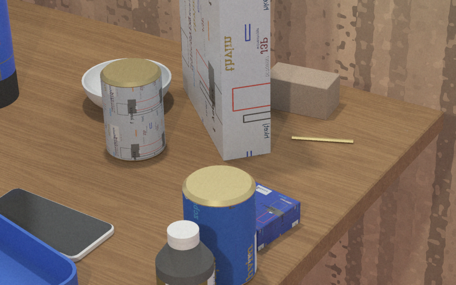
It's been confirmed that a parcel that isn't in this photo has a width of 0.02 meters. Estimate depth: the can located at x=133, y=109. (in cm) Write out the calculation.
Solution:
Real size ~ 7.2 cm
Edges: (103, 111), (163, 108)
Apparent size = sqrt((163 - 103)**2 + (111 - 108)**2) = 60 px
Focal length ~ 1090 px
Distance from the camera = focal length * real size / apparent size = 1090 * 7.2 / 60 = 130.8 cm
